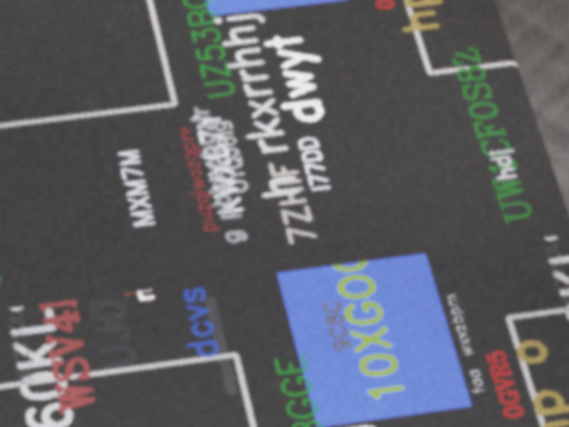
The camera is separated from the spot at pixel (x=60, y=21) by 49.5 centimeters.
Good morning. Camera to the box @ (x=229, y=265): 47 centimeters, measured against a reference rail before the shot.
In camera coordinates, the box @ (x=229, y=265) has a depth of 47 centimeters.
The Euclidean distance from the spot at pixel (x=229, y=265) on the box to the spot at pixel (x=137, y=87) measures 4.3 centimeters.
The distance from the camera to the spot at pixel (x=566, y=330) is 46.5 centimeters.
